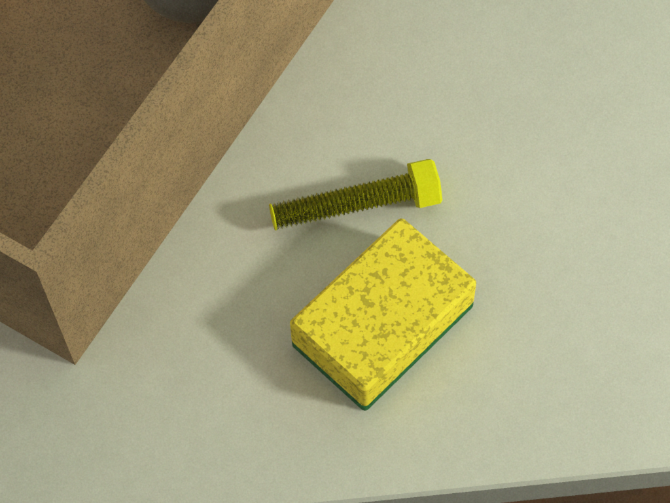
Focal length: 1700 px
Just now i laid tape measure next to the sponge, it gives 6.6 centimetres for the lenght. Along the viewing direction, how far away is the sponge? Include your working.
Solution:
Real span = 6.6 cm (your figure)
Edge pixels: (321, 372), (443, 253)
Span in the image = sqrt((443 - 321)^2 + (372 - 253)^2) = 170 px
Depth = focal length * real span / span in the image = 1700 * 6.6 / 170 = 66.0 cm
